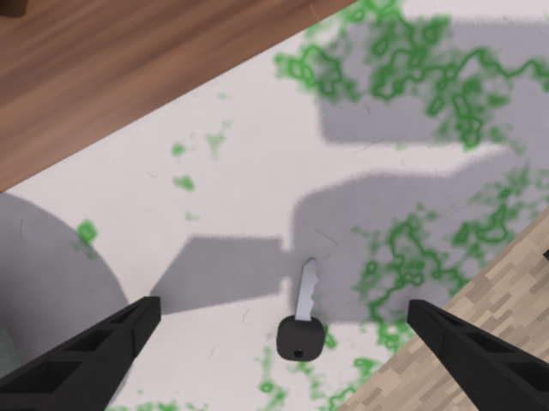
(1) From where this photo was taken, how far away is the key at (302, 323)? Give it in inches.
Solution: 3.8 inches
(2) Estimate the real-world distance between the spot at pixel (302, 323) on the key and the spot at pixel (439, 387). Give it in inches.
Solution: 55.1 inches
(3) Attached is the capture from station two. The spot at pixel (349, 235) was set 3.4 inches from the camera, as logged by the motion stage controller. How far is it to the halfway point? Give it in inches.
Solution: 1.7 inches
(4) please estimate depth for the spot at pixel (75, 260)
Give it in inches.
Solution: 3.3 inches
